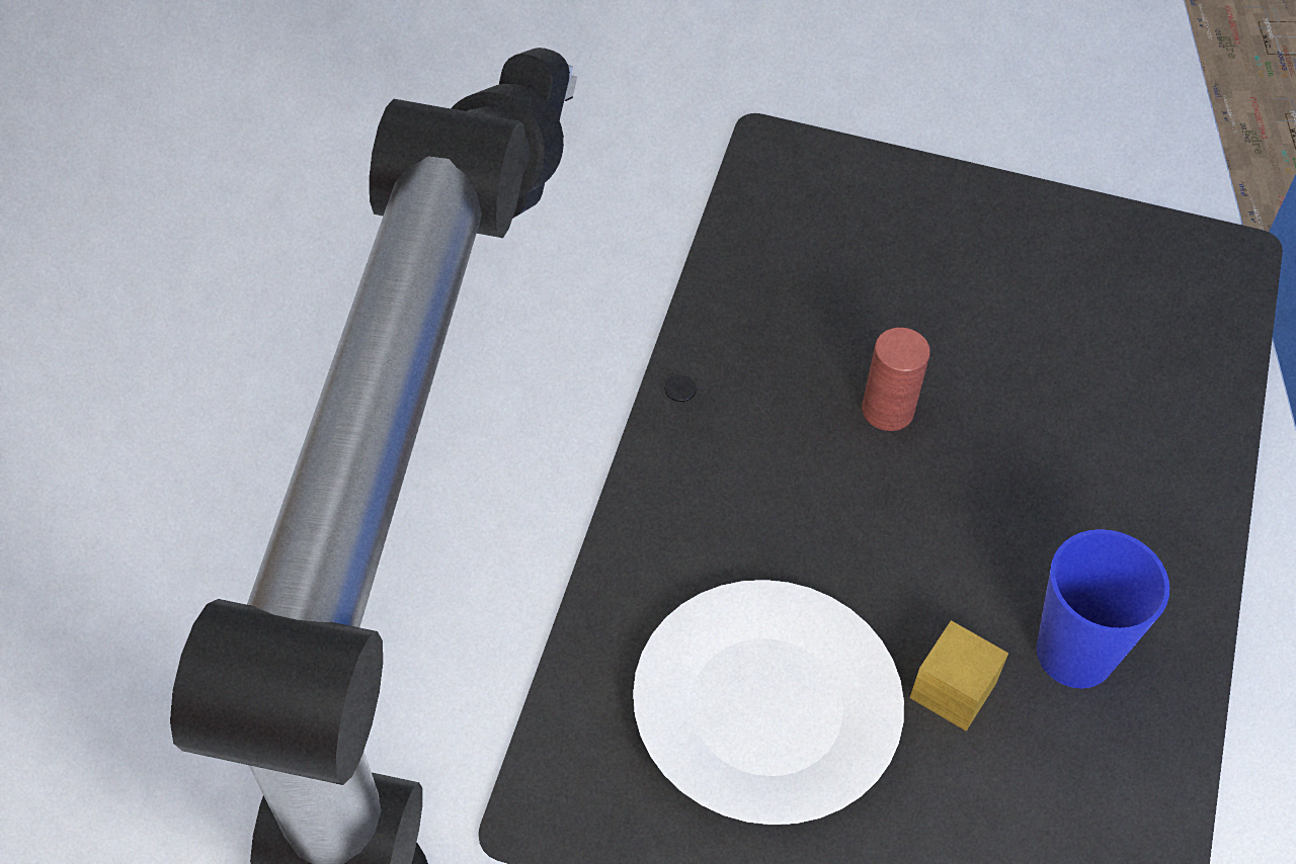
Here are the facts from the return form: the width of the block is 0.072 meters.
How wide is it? 0.072 meters
